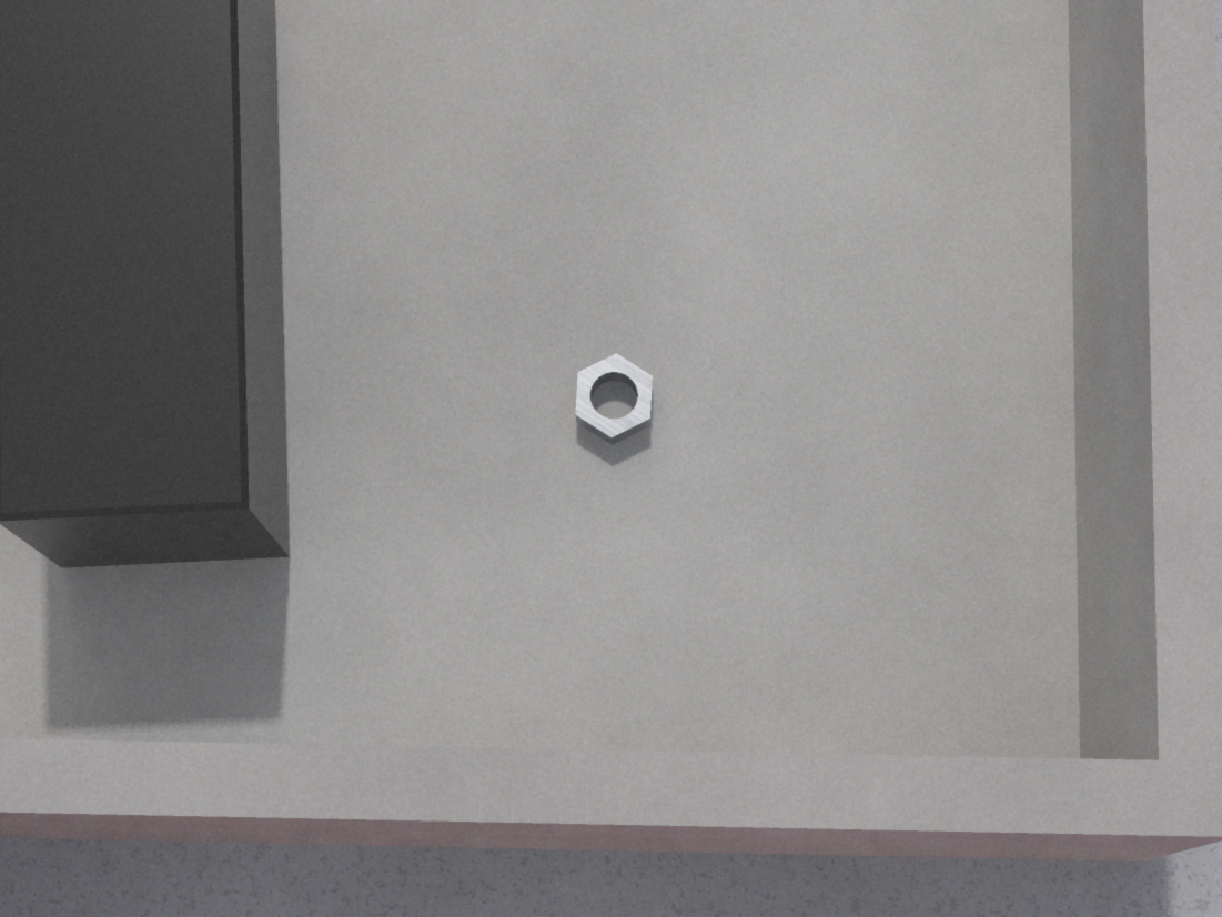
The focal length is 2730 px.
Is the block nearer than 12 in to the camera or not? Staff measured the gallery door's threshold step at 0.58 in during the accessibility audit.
no
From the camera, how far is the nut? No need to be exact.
about 18 in
